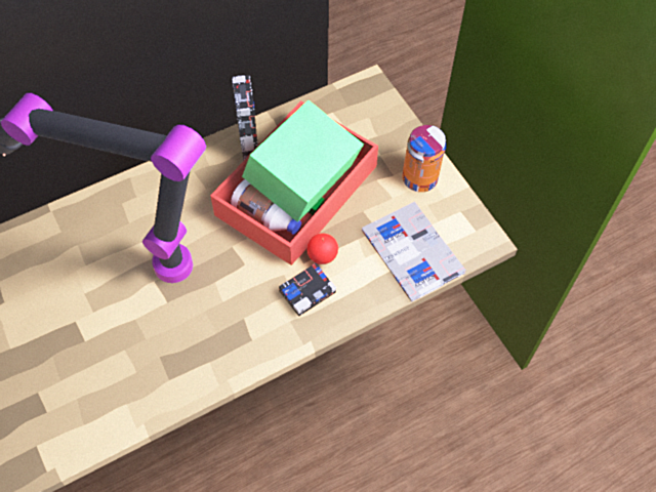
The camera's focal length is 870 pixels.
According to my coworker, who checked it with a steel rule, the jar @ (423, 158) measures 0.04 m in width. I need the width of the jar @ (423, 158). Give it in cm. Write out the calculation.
True span ≈ 4.0 cm, as given
No estimate is needed, so the answer is 4.0 cm.
